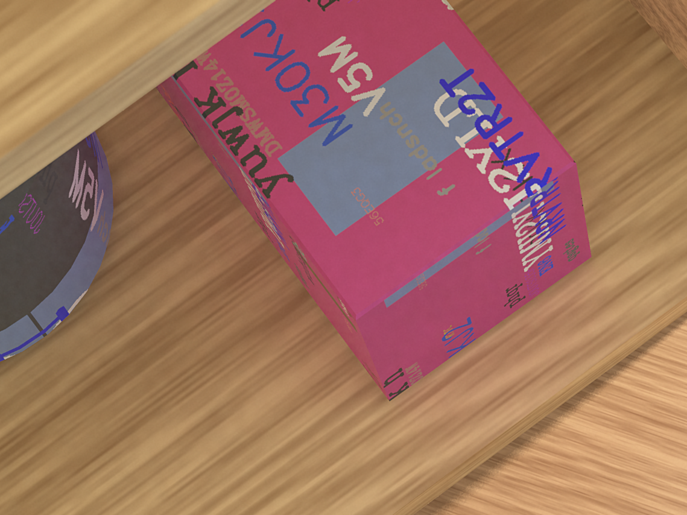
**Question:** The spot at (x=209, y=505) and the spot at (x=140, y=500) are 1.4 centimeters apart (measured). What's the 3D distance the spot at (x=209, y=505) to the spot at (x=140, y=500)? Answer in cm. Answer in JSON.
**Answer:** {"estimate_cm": 1.4}

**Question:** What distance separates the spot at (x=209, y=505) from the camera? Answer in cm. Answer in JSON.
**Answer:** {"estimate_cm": 62.4}

